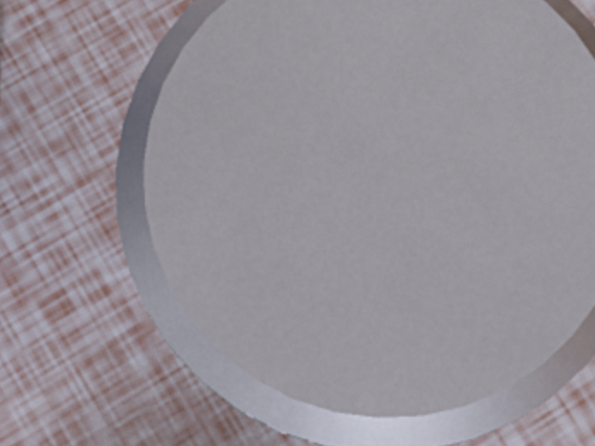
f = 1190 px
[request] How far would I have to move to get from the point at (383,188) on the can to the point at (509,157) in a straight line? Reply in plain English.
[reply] From the point at (383,188) on the can to the point at (509,157) it is 16 millimetres.
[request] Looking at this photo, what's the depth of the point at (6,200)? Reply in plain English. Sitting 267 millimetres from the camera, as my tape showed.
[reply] The camera sees the point at (6,200) at a depth of 267 millimetres.
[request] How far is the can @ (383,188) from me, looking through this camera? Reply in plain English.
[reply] Relative to the camera, the can @ (383,188) sits at a depth of 142 millimetres.
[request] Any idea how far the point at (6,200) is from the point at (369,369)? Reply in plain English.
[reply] The distance from the point at (6,200) to the point at (369,369) is 150 millimetres.
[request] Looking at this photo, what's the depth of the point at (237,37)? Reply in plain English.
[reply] Seen from the camera, the point at (237,37) lies at a depth of 146 millimetres.
